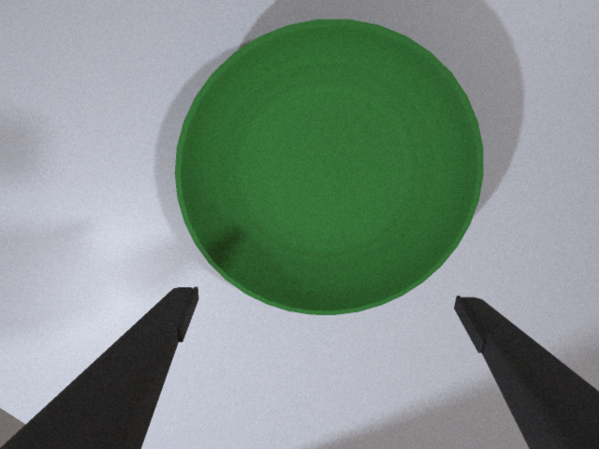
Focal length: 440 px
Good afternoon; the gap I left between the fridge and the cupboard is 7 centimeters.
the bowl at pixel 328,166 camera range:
25.2 centimeters
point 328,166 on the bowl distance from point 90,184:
14.3 centimeters
